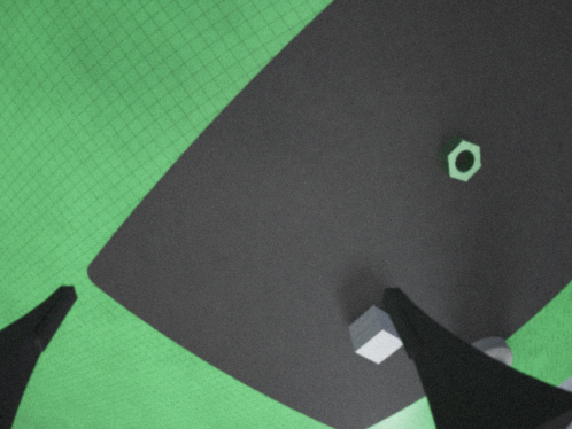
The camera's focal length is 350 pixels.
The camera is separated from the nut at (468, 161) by 22 centimetres.
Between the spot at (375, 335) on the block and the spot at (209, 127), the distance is 20 centimetres.
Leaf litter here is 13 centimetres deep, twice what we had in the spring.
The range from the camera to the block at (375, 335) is 26 centimetres.
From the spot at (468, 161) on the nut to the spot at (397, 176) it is 5 centimetres.
